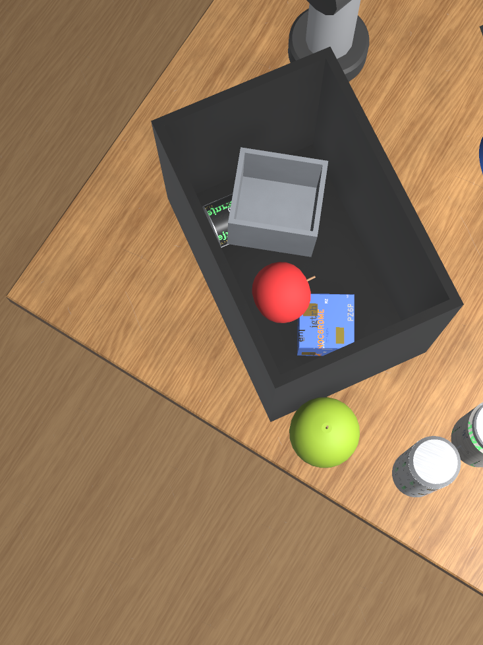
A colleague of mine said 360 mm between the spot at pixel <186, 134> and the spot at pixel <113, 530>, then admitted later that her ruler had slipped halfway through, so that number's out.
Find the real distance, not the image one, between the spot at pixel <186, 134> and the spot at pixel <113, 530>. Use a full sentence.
A string stretched from the spot at pixel <186, 134> to the spot at pixel <113, 530> would measure 1155 mm.
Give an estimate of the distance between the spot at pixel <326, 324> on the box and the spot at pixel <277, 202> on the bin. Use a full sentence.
Measured in 3D, the distance from the spot at pixel <326, 324> on the box to the spot at pixel <277, 202> on the bin is 153 mm.
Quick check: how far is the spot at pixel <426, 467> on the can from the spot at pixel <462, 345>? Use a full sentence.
The straight-line distance between the spot at pixel <426, 467> on the can and the spot at pixel <462, 345> is 217 mm.
